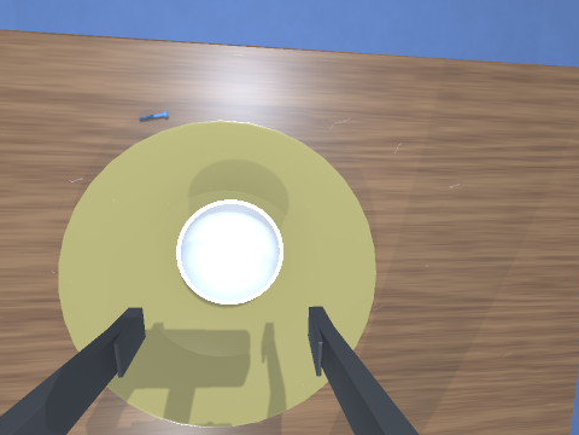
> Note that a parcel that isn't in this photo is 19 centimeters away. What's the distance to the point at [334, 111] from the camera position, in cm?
About 29.5 centimeters.
